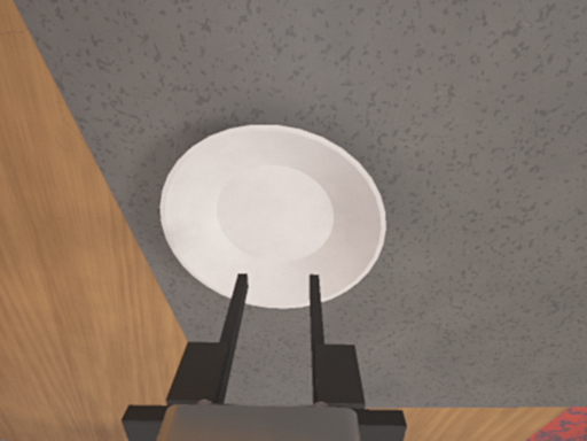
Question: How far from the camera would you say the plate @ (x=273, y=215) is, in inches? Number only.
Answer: 9.5

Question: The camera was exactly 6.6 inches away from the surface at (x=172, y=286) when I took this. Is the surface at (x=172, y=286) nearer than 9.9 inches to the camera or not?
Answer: yes

